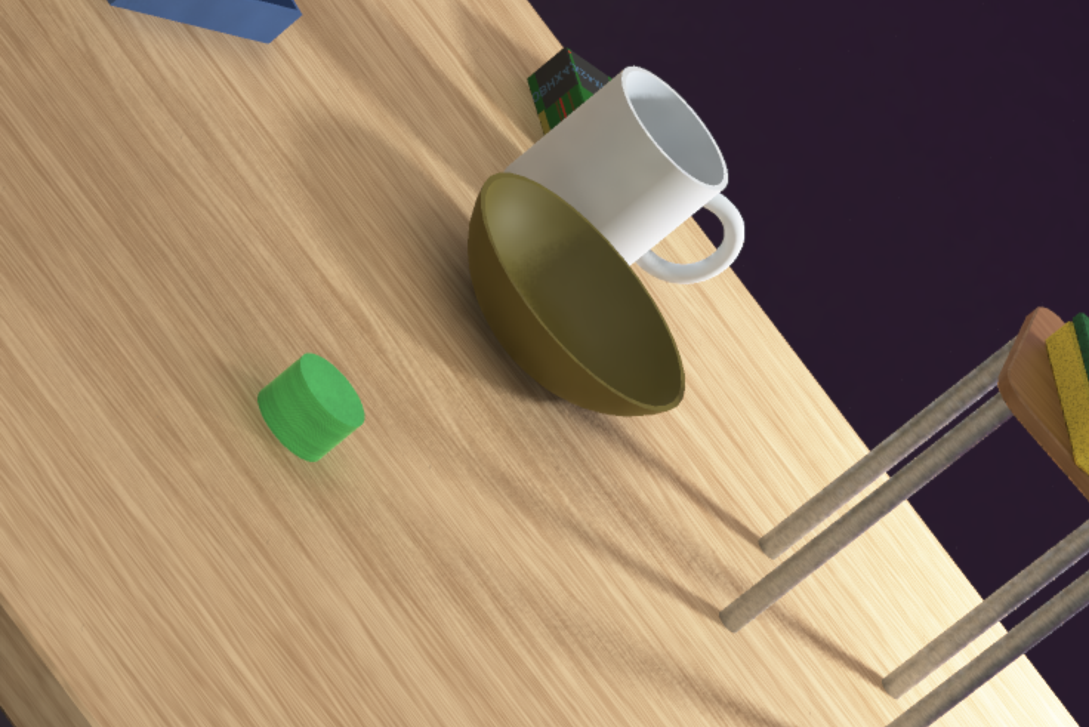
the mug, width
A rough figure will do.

Roughly 0.1 meters.

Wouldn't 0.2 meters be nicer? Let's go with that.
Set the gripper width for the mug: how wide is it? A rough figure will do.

Roughly 0.1 meters.

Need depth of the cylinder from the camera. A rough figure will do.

Roughly 2.6 meters.

